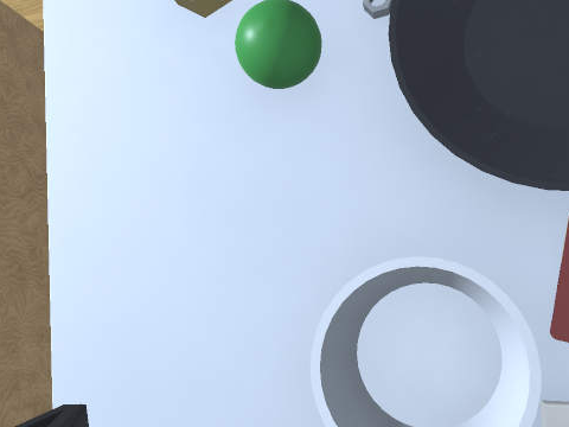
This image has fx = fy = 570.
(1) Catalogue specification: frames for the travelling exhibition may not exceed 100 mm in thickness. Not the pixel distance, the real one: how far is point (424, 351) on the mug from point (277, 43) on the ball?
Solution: 144 mm
